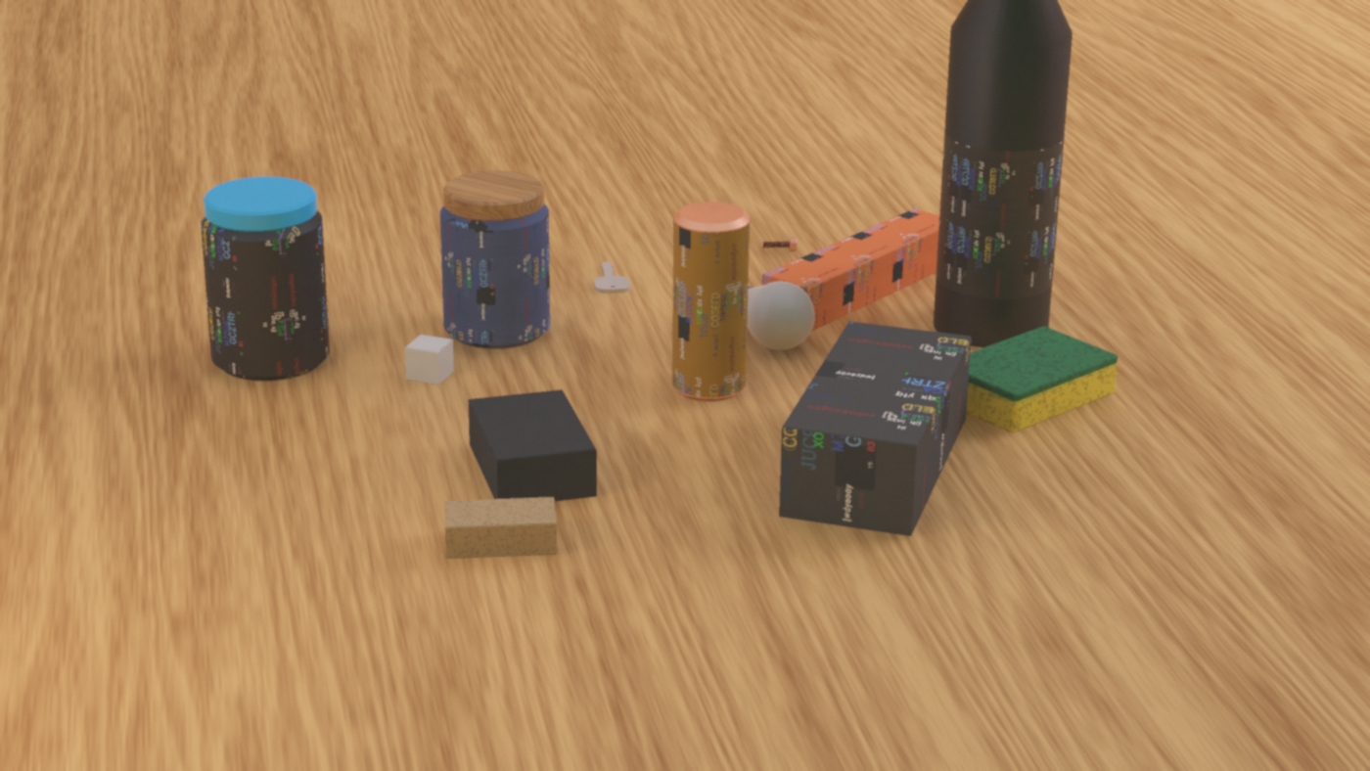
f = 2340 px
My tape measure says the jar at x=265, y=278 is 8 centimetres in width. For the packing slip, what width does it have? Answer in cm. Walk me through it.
Physical span = 8.0 cm (your figure)
There's nothing to calculate: the width is 8.0 cm.
